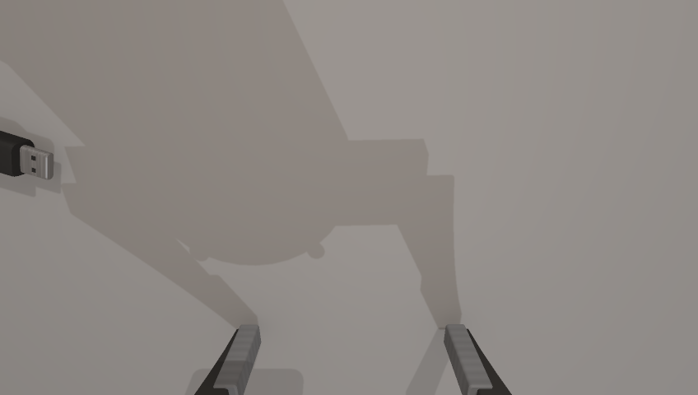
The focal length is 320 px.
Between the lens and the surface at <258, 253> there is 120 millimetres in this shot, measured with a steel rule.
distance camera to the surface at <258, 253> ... 120 millimetres
